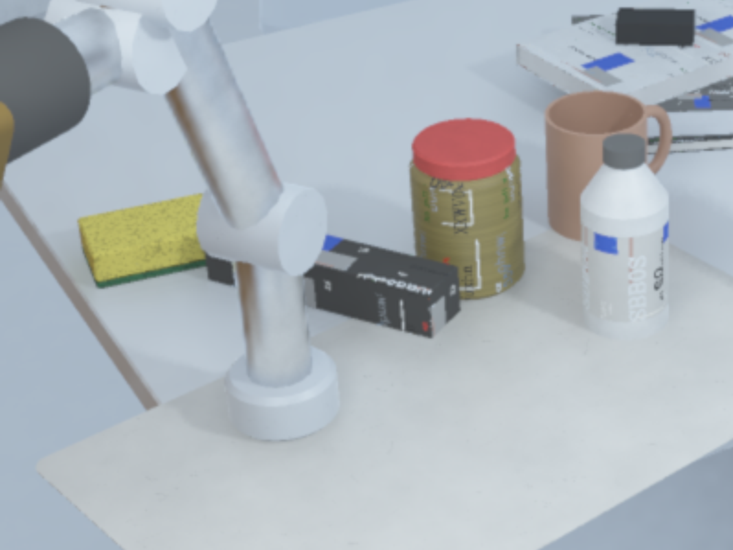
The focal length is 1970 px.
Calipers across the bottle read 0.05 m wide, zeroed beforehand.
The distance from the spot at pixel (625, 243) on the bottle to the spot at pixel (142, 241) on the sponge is 0.31 m.
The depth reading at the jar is 1.17 m.
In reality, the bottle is 0.05 m wide.
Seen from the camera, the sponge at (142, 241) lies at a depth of 1.23 m.
